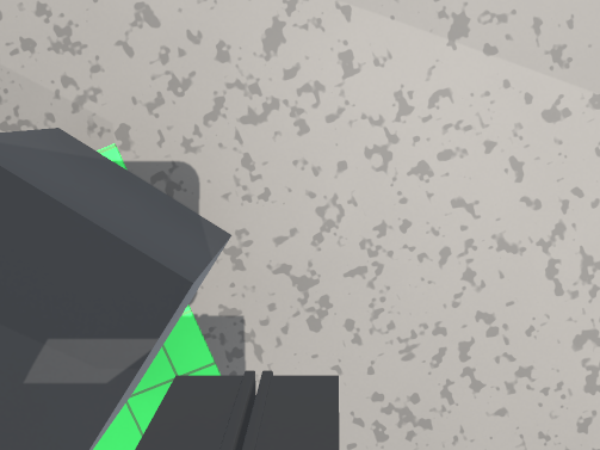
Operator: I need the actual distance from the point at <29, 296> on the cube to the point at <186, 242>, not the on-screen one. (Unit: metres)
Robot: around 0.03m
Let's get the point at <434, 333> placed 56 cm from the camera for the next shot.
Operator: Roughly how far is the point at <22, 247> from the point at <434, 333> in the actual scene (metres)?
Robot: around 0.093m
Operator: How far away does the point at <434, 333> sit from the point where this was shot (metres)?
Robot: around 0.169m
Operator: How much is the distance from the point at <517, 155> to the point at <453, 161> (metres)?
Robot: around 0.014m
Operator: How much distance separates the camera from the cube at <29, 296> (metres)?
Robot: around 0.124m
